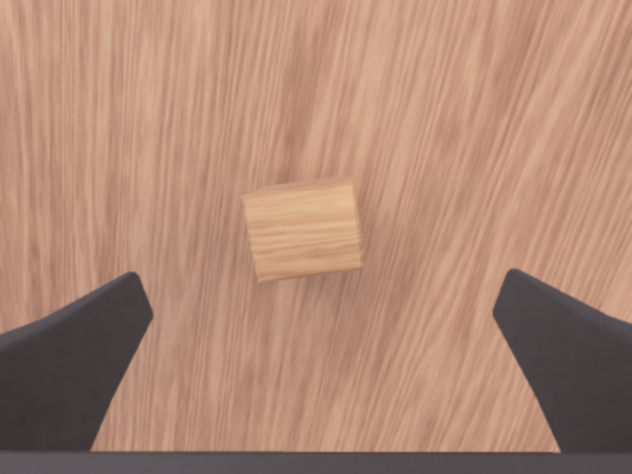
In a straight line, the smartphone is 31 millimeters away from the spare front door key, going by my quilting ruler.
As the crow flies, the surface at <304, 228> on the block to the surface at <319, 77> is 76 millimeters.
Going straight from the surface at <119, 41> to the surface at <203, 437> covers 216 millimeters.
